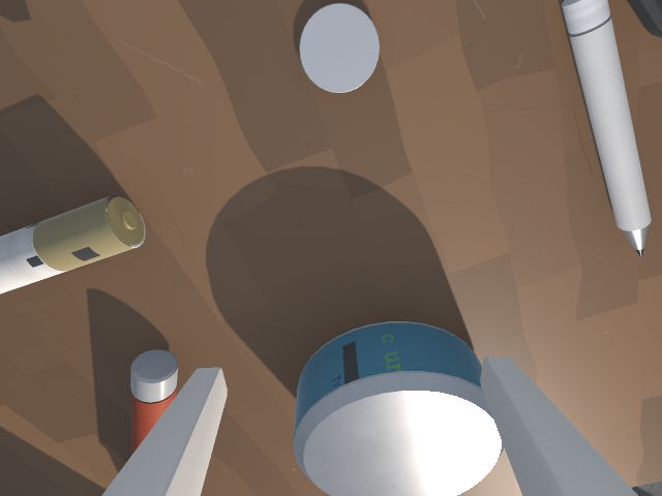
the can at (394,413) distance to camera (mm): 139
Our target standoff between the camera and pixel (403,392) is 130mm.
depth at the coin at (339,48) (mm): 110
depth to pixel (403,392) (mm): 133
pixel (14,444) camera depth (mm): 200
